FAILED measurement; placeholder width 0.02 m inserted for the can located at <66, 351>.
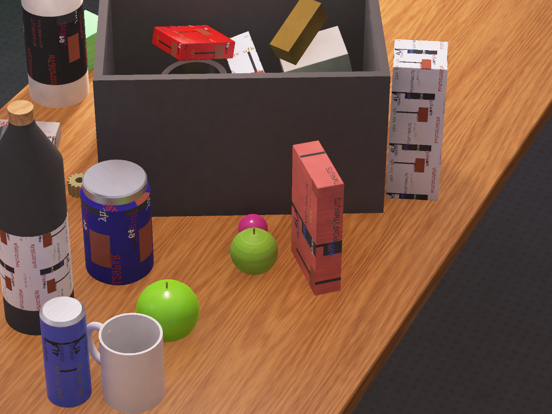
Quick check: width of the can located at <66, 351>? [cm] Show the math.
Distance ≈ 208.5 cm
Endpoints: (43, 354), (88, 350)
Span in pixels = √((88 - 43)² + (354 - 350)²) = 45 px
Focal length ≈ 1800 px
Actual span = distance · span in pixels / focal length = 208.5 · 45 / 1800 = 5.2 cm
